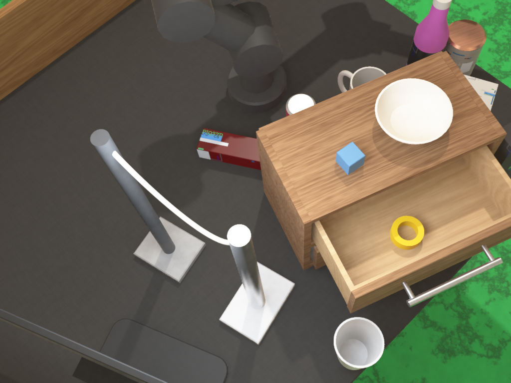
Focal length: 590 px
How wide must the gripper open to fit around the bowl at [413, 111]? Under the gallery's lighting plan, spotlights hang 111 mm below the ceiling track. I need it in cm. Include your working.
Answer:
Distance ≈ 88.5 cm
Endpoints: (375, 107), (452, 115)
Apparent span = sqrt((452 - 375)^2 + (115 - 107)^2) = 77 px
Physical span = distance * apparent span / focal length = 88.5 * 77 / 590 = 11.6 cm
